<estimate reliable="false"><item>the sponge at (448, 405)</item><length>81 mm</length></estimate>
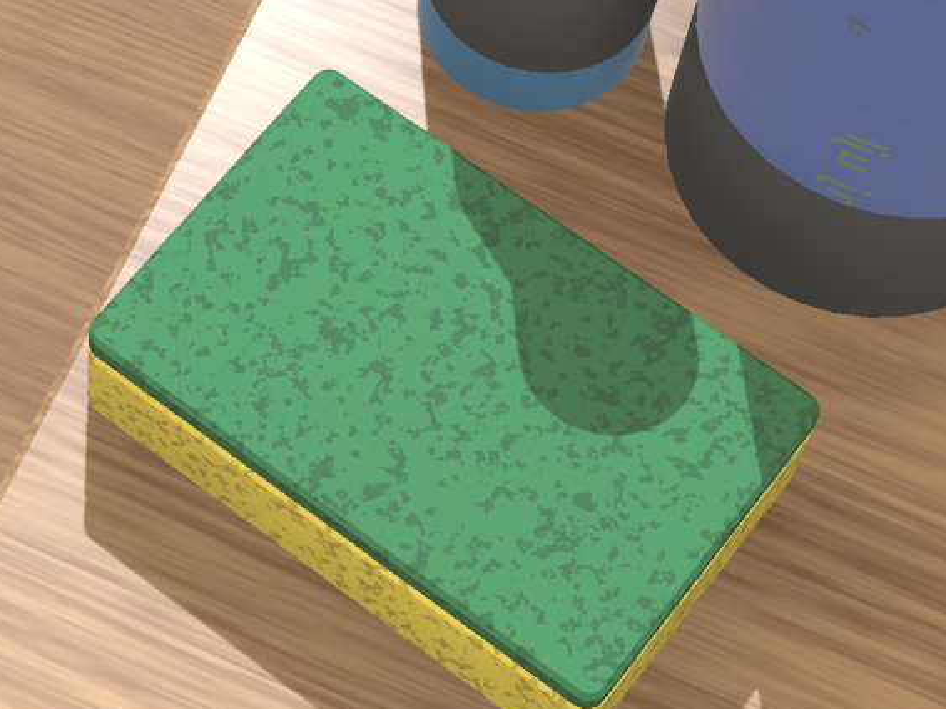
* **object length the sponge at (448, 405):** 114 mm
